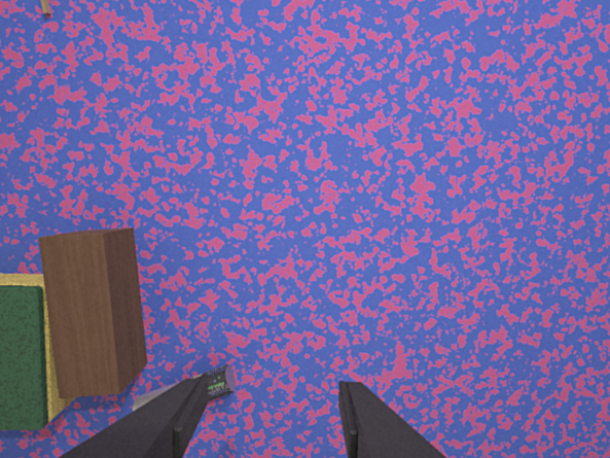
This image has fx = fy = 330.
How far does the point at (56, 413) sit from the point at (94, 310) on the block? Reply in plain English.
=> They're about 8 cm apart.
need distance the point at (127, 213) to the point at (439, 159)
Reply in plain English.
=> About 21 cm apart.
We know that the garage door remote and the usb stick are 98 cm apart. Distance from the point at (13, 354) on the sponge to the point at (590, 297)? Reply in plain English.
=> Looks like 38 cm.
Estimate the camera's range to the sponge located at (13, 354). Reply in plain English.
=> It's roughly 19 cm from the lens.
